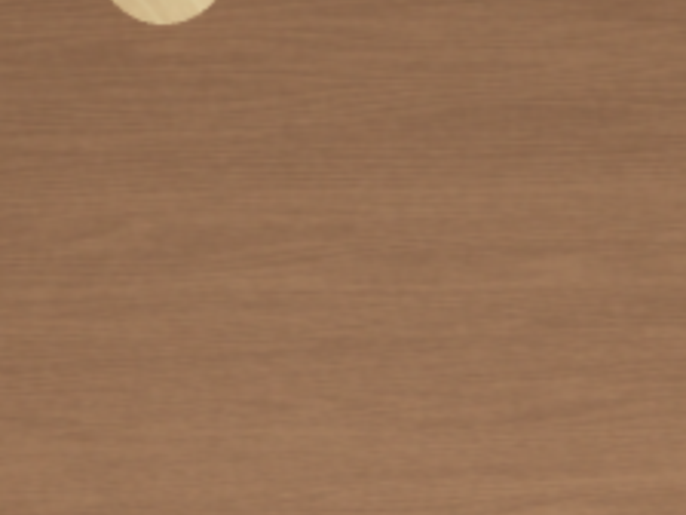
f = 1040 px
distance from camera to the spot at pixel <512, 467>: 42.7cm
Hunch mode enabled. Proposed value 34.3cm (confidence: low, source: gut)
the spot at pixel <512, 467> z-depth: 42.7cm
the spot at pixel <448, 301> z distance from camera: 38.4cm
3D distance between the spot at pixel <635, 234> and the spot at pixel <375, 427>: 11.9cm
